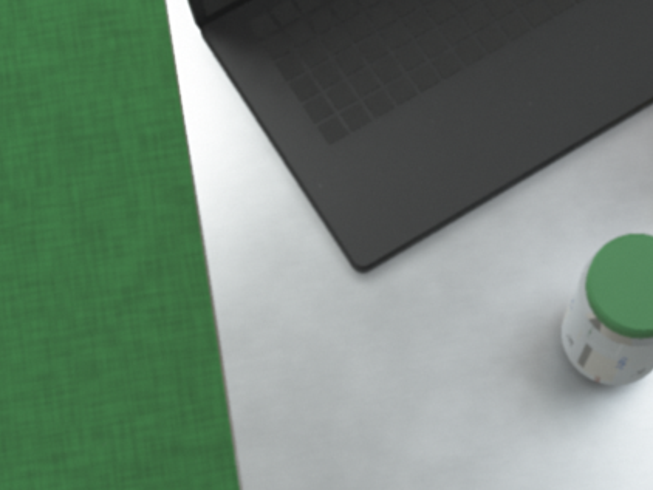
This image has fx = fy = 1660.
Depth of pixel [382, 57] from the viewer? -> 1174 mm.
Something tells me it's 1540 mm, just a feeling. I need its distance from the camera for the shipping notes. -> 1174 mm.
